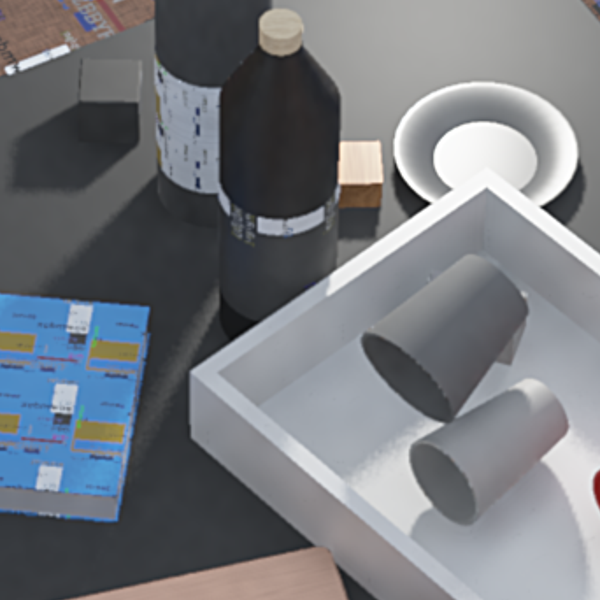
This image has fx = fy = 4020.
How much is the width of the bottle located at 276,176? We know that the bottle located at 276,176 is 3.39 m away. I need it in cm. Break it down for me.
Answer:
Depth = 339.0 cm (given)
Opposite edges: (218, 175), (339, 175)
Apparent size = 339 − 218 = 121 px
True size = depth × apparent size ÷ focal length = 339.0 × 121 ÷ 4020 = 10.2 cm
